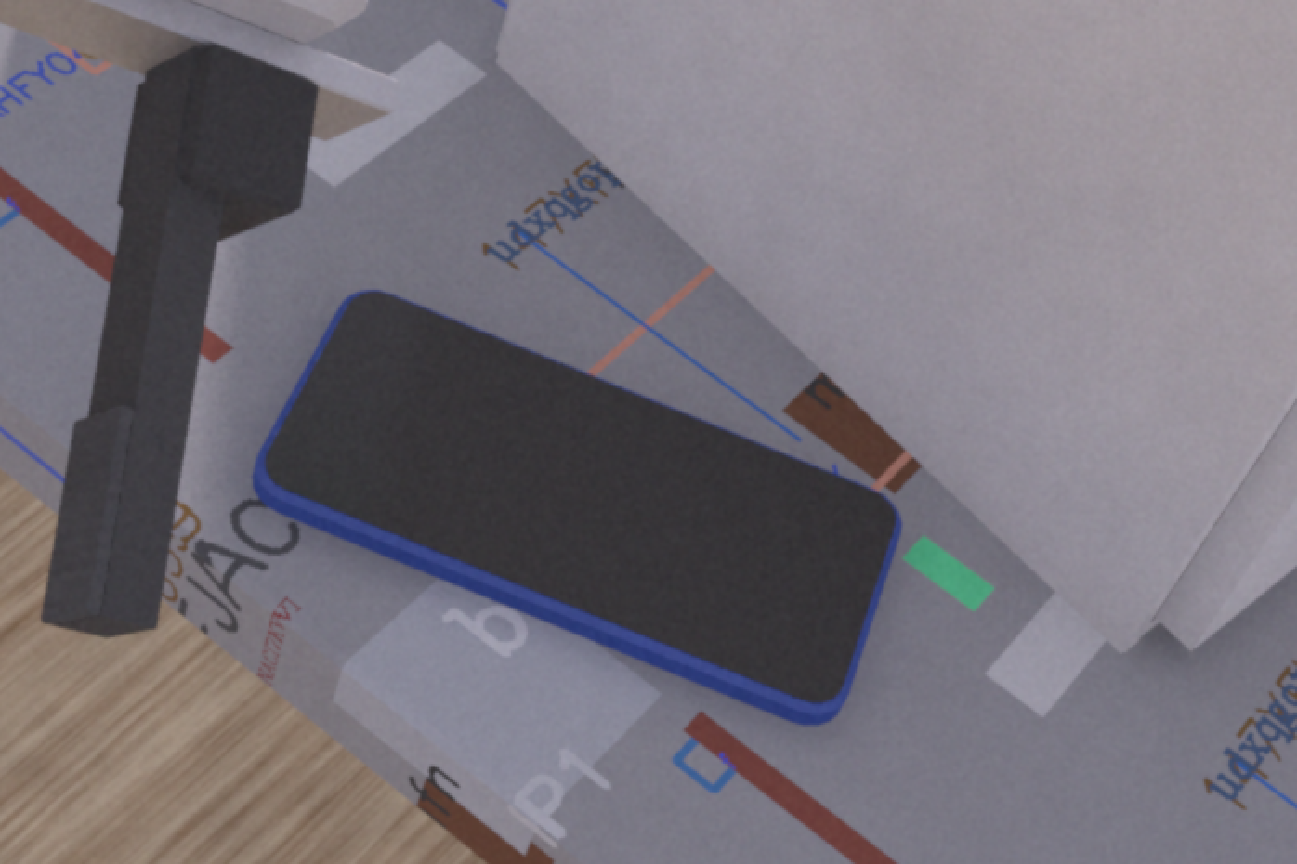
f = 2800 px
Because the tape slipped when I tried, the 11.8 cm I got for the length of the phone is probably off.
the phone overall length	14.6 cm
